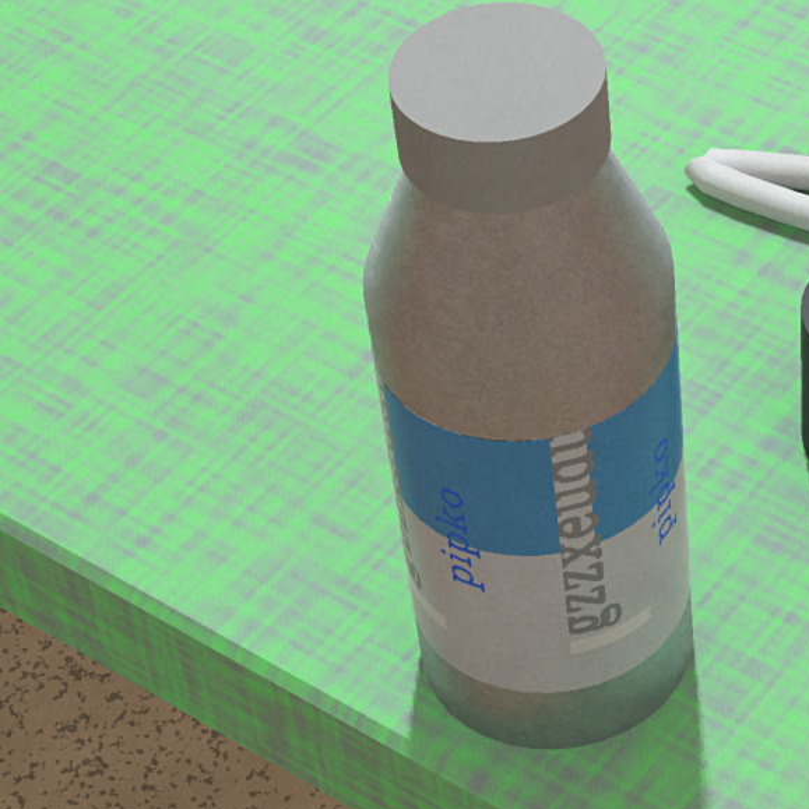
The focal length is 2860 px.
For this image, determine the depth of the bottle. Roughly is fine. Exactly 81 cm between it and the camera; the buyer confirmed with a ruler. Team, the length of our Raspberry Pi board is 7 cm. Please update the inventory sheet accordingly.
No need to estimate: it's 81 cm.
